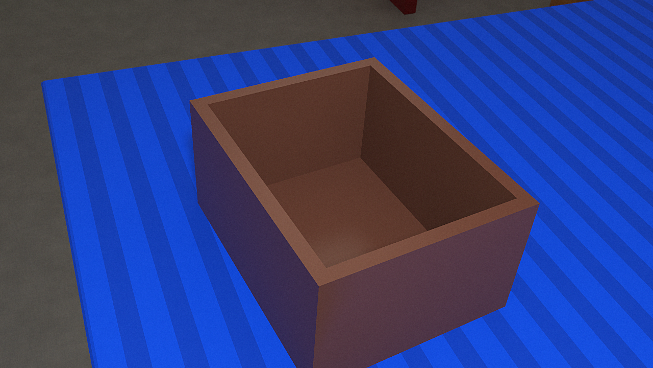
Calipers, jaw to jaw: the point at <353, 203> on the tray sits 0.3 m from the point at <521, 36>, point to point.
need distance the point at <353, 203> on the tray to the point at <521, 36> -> I get 0.3 m.
